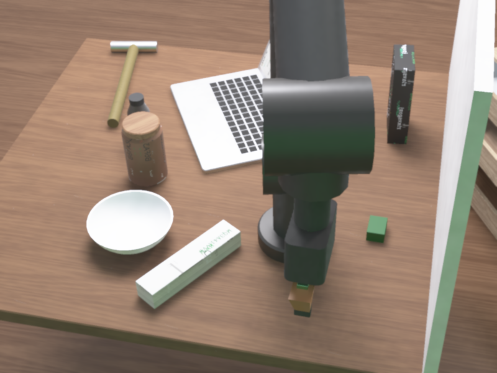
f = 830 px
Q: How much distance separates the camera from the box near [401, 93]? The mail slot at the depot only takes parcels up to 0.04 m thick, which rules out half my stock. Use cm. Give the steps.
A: Real span ~ 20.1 cm
Edges: (396, 144), (405, 45)
Span in pixels = sqrt((405 - 396)**2 + (144 - 45)**2) = 99 px
Depth = focal length * real span / span in pixels = 830 * 20.1 / 99 = 168.5 cm
